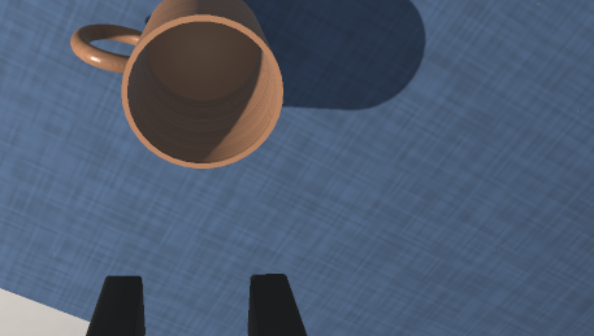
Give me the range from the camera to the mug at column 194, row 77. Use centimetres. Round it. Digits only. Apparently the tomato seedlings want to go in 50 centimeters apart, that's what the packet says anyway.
36
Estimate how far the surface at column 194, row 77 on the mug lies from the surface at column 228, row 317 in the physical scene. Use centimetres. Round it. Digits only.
23
